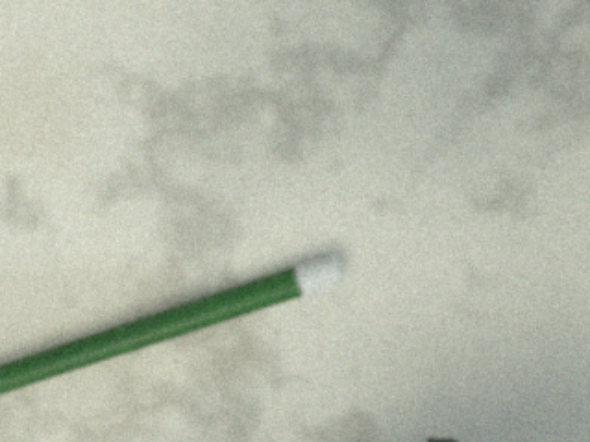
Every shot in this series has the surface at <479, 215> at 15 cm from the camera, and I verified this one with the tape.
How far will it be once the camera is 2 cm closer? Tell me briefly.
Going by the figure you gave, it's 13 cm.
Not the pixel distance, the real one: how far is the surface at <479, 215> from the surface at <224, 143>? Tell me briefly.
Straight-line distance, the surface at <479, 215> to the surface at <224, 143>: 5 cm.
